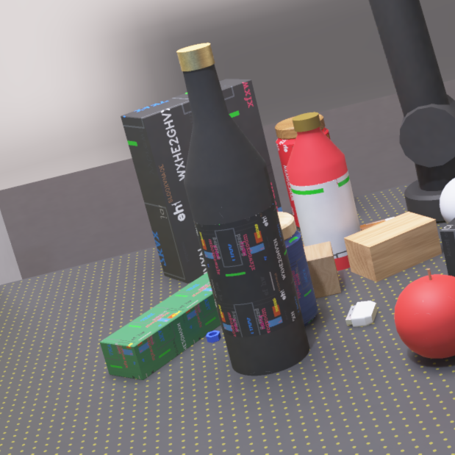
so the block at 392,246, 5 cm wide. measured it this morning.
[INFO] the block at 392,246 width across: 5 cm
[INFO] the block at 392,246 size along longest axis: 9 cm
